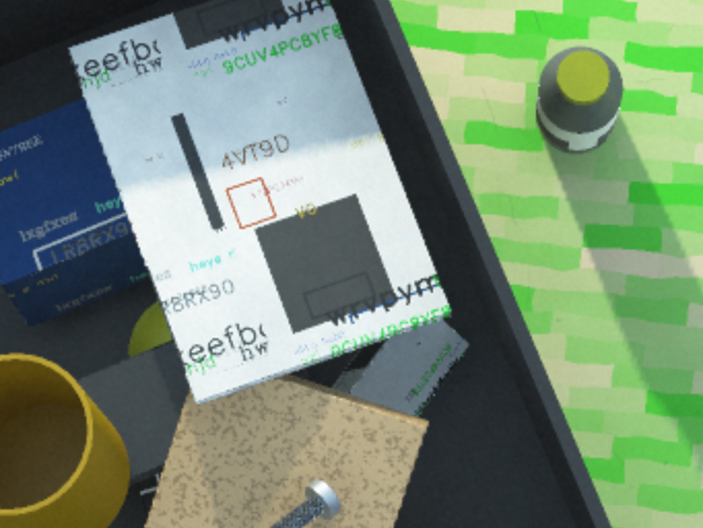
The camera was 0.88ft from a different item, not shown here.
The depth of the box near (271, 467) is 5.7ft.
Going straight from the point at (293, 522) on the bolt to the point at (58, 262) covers 0.7ft.
